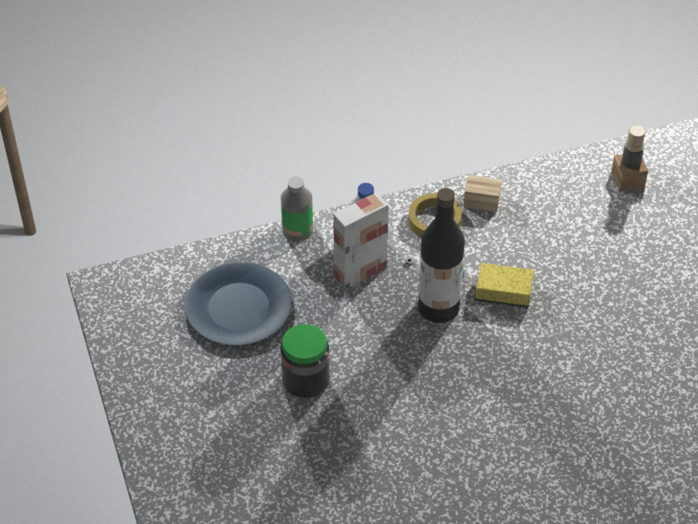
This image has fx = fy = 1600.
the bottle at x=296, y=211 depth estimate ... 2.97 m
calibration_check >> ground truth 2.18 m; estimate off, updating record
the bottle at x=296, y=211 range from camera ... 2.18 m
